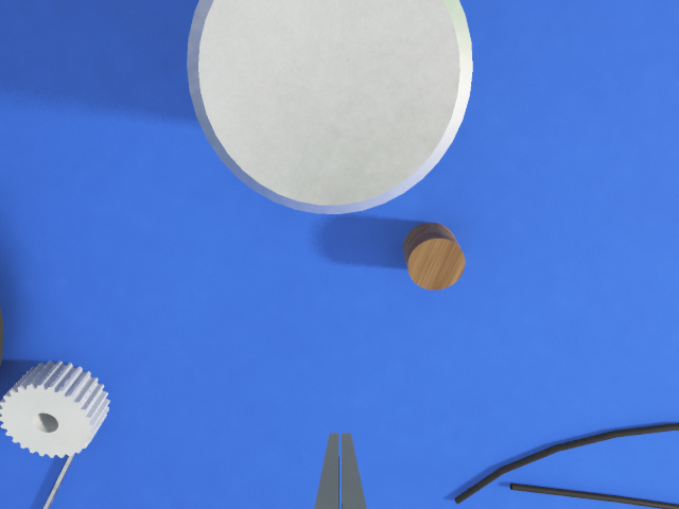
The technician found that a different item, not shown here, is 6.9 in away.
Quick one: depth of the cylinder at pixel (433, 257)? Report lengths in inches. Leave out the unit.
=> 9.6
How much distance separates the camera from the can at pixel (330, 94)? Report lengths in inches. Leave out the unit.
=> 5
